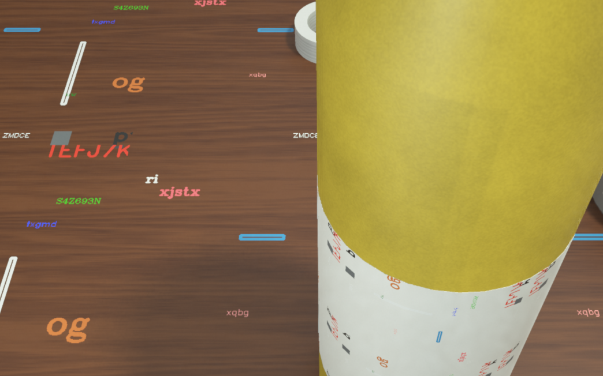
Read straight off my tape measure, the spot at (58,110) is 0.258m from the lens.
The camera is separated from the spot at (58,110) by 0.258m.
